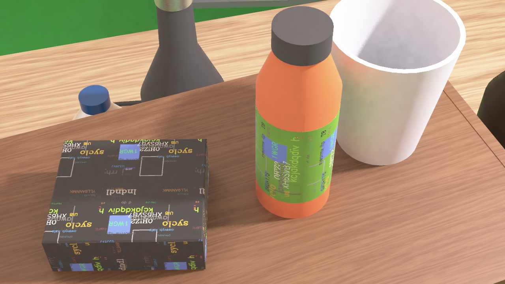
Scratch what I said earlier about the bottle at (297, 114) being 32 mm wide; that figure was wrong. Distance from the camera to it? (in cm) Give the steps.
True size ~ 4.4 cm
Opposite edges: (255, 112), (339, 112)
Size in the image = 339 - 255 = 84 px
Focal length ~ 700 px
Depth = focal length * true size / size in the image = 700 * 4.4 / 84 = 36.7 cm
